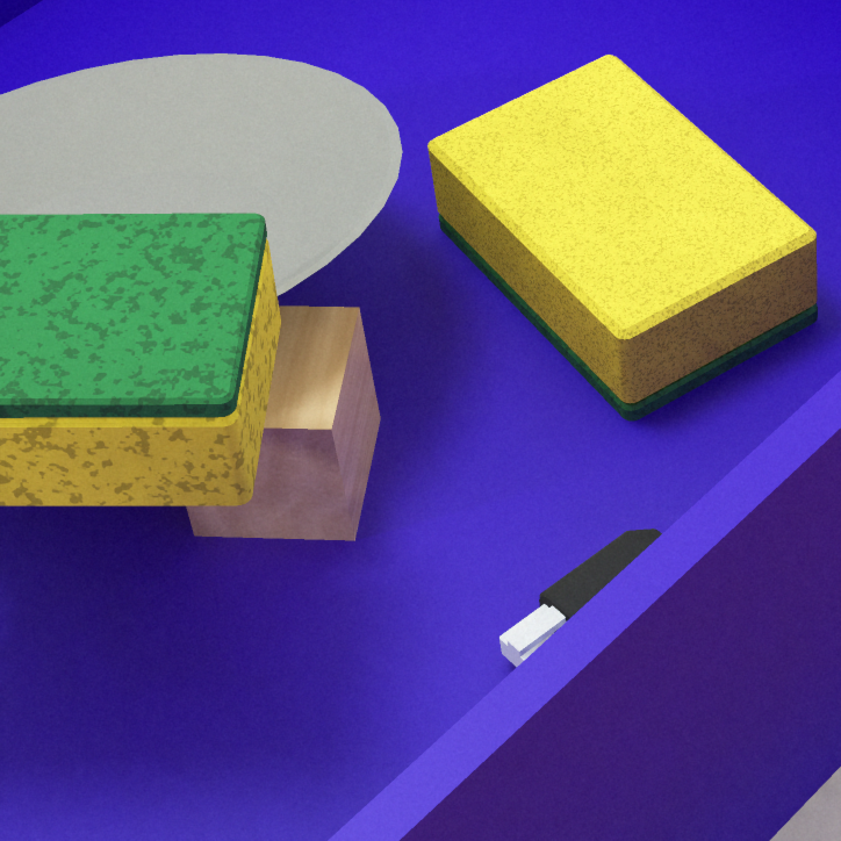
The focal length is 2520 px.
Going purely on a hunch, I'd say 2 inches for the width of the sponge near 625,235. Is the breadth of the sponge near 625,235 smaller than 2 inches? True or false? False.
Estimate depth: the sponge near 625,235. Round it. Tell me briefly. Around 27 inches.
